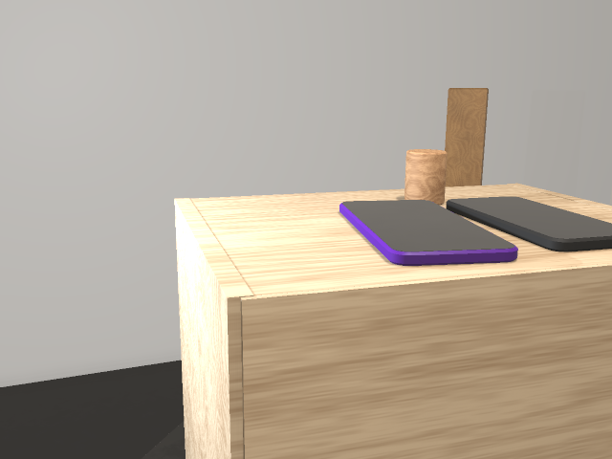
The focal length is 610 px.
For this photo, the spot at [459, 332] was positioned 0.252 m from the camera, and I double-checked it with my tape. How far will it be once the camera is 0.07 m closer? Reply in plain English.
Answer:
It works out to 0.182 m.
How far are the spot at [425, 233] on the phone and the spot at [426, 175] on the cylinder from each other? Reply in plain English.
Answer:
Taking depth into account, the spot at [425, 233] on the phone and the spot at [426, 175] on the cylinder are 0.108 m apart.
